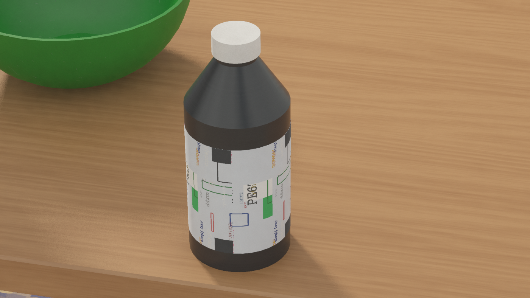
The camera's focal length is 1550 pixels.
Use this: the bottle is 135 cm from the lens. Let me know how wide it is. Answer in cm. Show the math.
Distance from the camera = 135.0 cm, as given
Edge pixels: (185, 146), (290, 146)
Size in pixels = 290 − 185 = 105 px
True size = distance from the camera × size in pixels / focal length = 135.0 × 105 / 1550 = 9.1 cm
